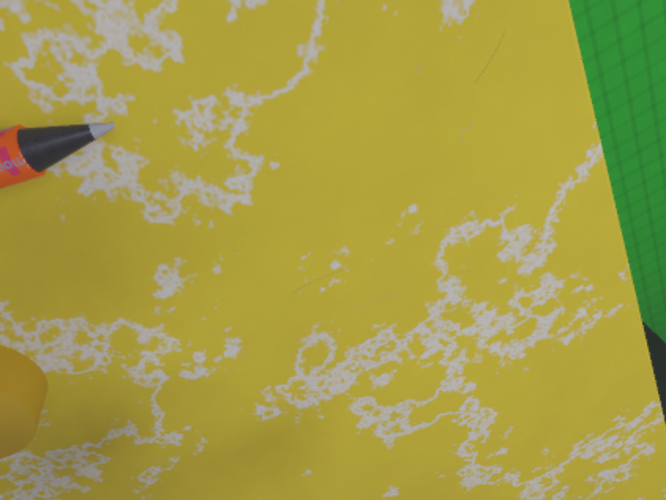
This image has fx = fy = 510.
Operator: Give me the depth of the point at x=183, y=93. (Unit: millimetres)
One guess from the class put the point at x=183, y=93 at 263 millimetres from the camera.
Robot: 160 mm
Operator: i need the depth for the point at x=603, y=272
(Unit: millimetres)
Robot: 246 mm
